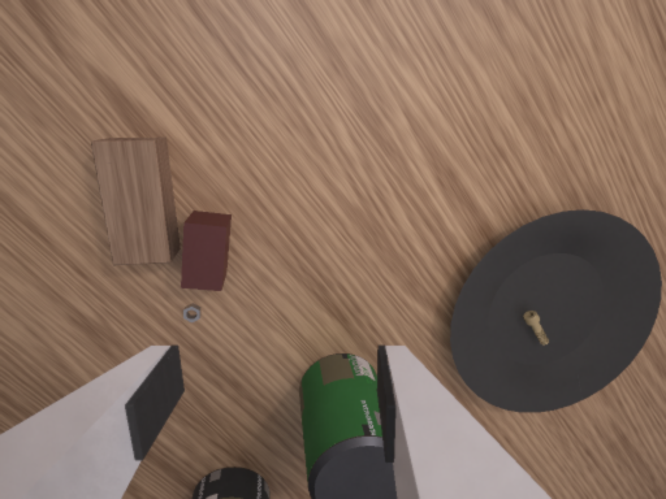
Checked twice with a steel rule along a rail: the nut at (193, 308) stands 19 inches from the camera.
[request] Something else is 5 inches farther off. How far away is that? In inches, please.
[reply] 24
